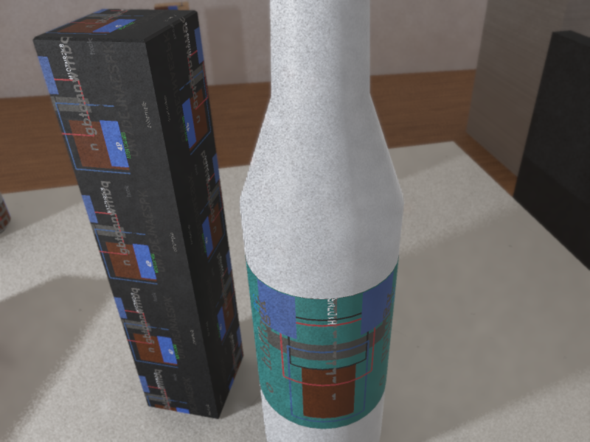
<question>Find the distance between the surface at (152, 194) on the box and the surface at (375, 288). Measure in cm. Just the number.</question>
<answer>9</answer>
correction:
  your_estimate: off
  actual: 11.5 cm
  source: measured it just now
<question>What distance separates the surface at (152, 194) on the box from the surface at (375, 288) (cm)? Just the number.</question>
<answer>11.5</answer>
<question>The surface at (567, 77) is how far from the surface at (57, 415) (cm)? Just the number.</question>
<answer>64.8</answer>
